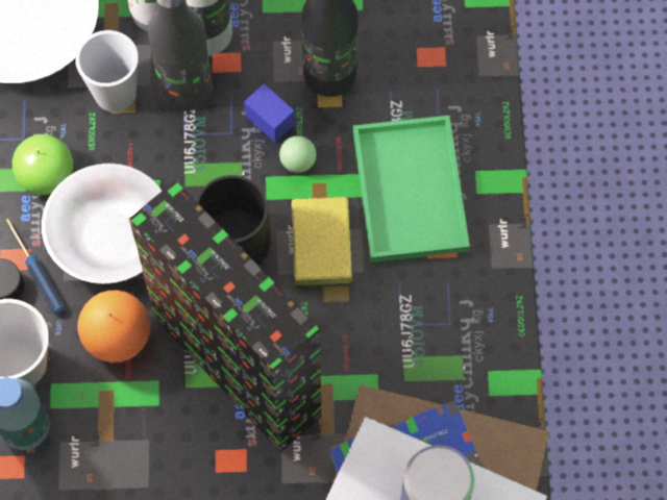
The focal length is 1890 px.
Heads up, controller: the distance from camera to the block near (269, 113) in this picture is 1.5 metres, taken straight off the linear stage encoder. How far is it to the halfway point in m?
0.75 metres
